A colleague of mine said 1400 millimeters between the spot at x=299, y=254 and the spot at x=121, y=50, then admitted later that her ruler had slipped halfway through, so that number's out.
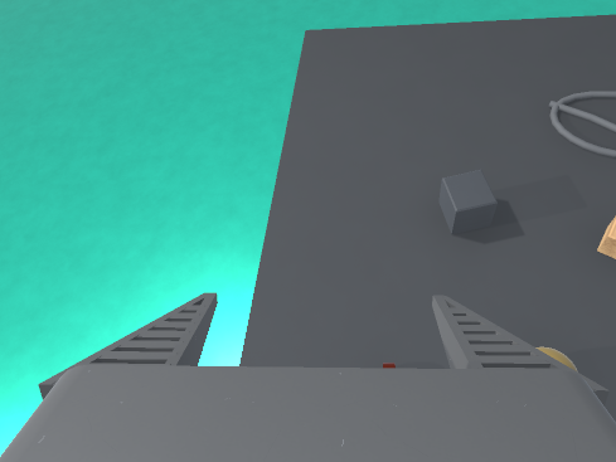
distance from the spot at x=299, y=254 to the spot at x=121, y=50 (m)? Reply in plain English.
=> A string stretched from the spot at x=299, y=254 to the spot at x=121, y=50 would measure 1.88m.
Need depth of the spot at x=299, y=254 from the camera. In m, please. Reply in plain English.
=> The spot at x=299, y=254 is at a depth of 0.432m.
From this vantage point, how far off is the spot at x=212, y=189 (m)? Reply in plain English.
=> Measured from the camera, the spot at x=212, y=189 is 1.475m away.
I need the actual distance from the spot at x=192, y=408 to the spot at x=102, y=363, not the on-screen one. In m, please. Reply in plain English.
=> From the spot at x=192, y=408 to the spot at x=102, y=363 it is 0.052m.
